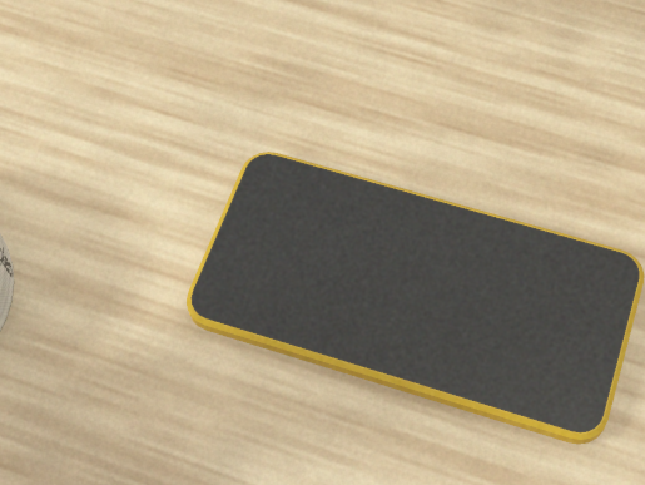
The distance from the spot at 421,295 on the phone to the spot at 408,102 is 3.5 in.
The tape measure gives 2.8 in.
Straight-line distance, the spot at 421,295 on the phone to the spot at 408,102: 2.8 in.
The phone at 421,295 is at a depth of 14.3 in.
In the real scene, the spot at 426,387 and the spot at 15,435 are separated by 4.6 in, point to point.
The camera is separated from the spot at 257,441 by 13.9 in.
